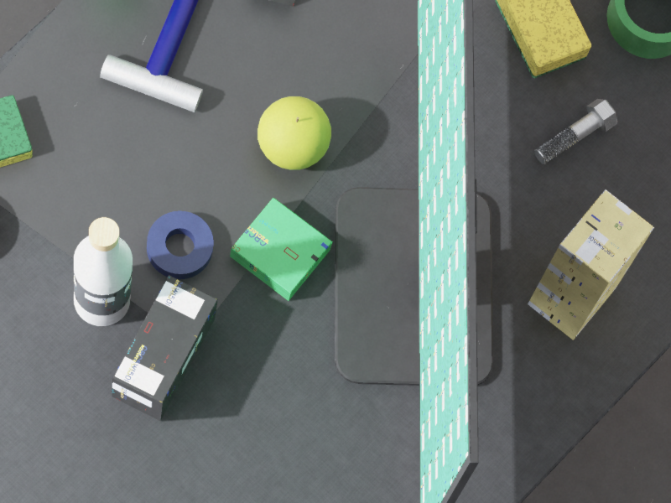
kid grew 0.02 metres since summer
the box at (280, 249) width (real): 0.08 metres
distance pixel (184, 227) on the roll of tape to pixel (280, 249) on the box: 0.11 metres
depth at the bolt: 3.02 metres
